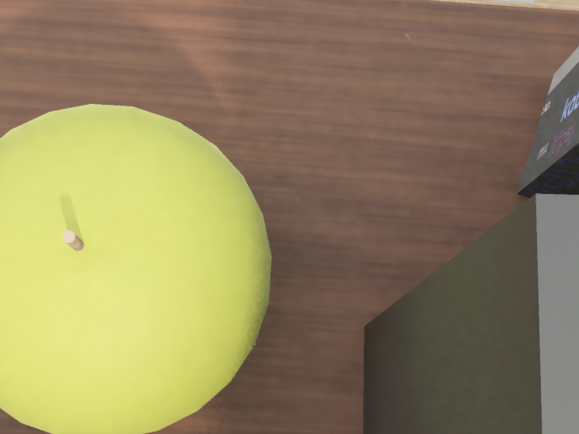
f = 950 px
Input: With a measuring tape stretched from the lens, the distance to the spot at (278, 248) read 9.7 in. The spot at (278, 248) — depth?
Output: No need to estimate: it's 9.7 in.
